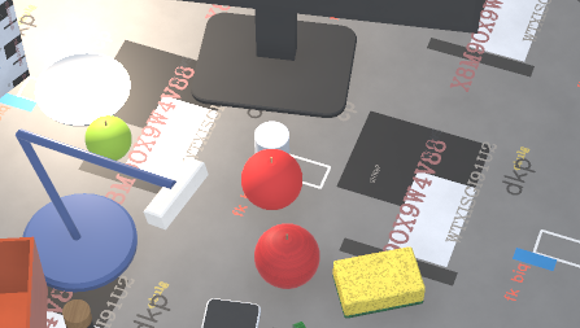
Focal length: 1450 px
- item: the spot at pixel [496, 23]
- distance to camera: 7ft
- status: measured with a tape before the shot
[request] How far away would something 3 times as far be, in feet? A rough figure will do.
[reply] 21ft
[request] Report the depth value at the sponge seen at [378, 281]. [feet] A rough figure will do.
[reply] 6ft
